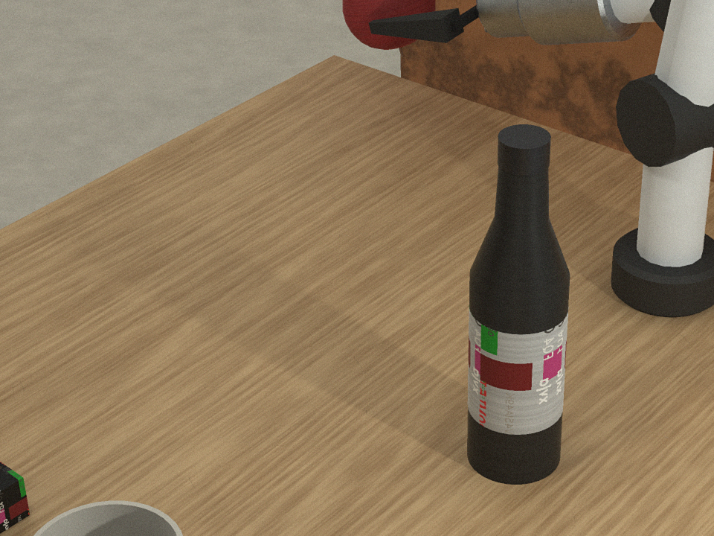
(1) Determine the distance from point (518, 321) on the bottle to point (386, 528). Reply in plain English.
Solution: 15.3 centimeters
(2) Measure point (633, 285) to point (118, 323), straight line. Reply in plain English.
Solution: Just about 37.6 centimeters.
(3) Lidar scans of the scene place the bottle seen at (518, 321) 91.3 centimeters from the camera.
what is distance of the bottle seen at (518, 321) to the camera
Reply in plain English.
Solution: It's 91.3 centimeters away.
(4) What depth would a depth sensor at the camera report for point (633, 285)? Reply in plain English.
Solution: 112.1 centimeters.
